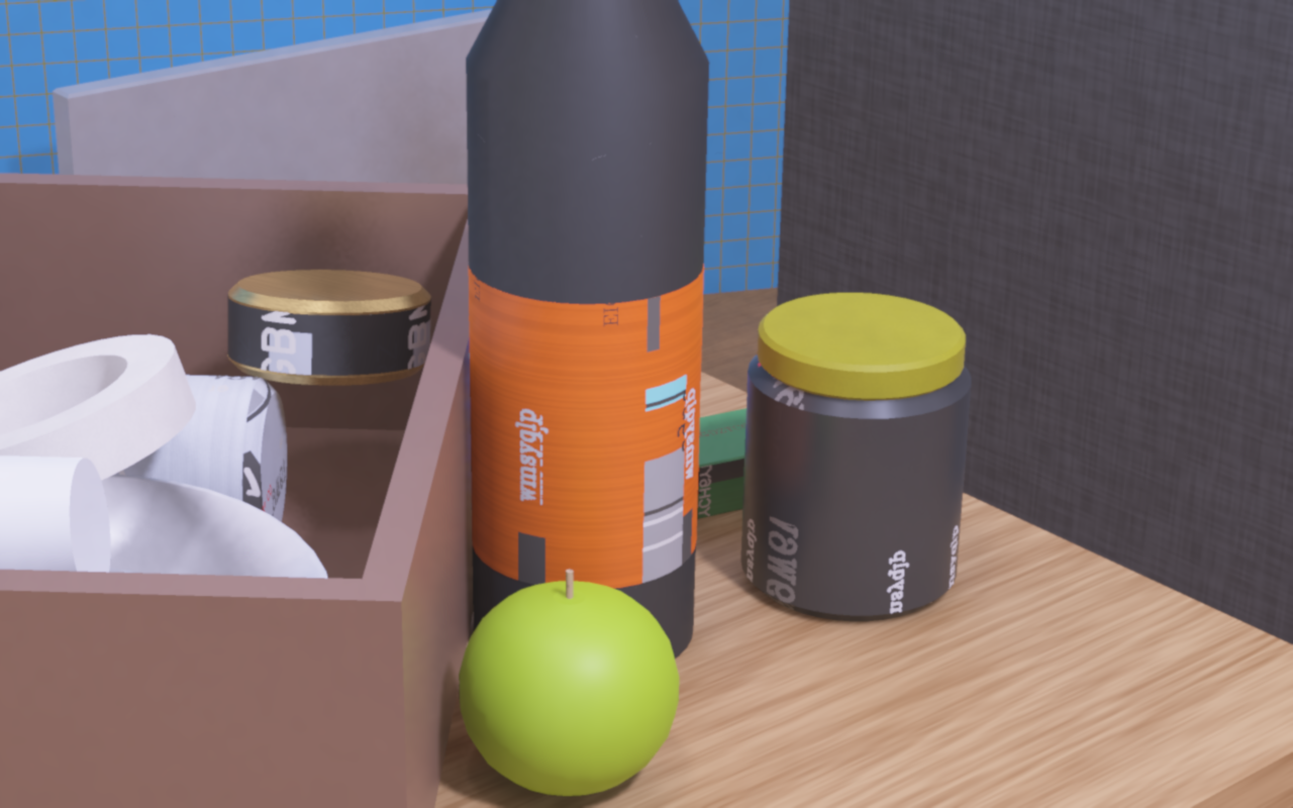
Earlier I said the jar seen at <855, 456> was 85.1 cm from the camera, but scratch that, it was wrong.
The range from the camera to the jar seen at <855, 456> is 93.6 cm.
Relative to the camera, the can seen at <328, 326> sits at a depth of 97.9 cm.
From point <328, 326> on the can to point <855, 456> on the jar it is 22 cm.
